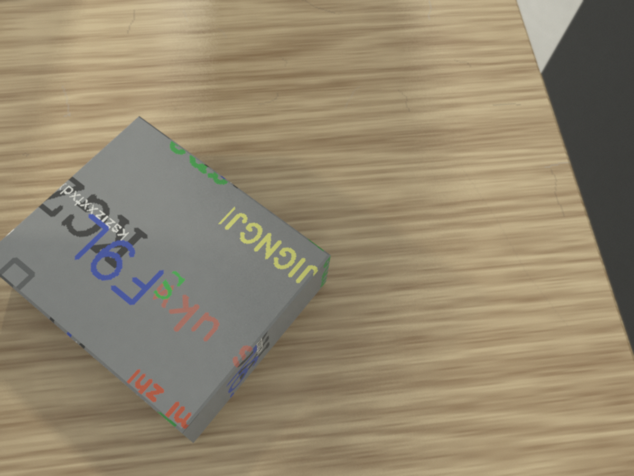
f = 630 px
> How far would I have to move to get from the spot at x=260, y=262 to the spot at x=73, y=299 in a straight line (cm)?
6 cm.
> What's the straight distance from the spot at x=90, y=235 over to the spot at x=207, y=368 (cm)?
6 cm.
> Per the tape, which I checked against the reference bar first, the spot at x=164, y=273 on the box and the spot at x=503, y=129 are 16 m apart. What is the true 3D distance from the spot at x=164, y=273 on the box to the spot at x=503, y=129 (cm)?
About 15.5 cm, going by the photo. Is 16 m a typo?
